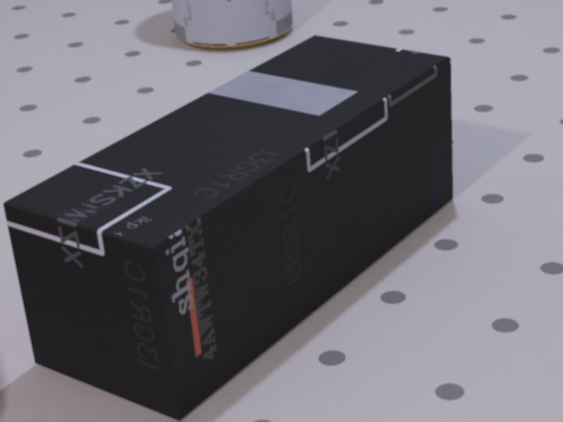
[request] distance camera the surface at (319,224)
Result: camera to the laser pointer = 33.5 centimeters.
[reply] Around 46.4 centimeters.
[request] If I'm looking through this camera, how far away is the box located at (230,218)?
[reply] It's 41.7 centimeters away.
